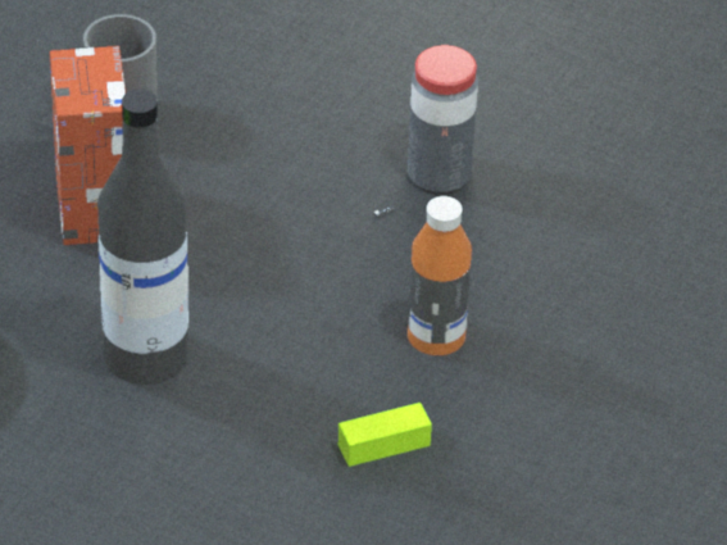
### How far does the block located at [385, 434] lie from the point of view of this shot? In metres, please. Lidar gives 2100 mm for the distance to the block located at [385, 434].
2.1m

